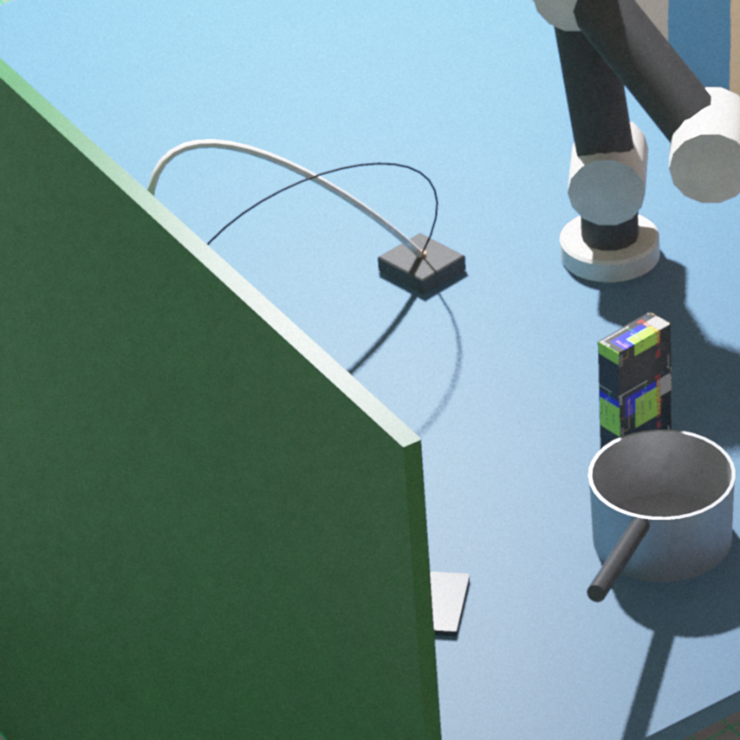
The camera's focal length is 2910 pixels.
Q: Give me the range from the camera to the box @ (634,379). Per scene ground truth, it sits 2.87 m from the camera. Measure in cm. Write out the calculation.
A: Distance ≈ 287.0 cm, as given
There's nothing to calculate: the depth is 287.0 cm.
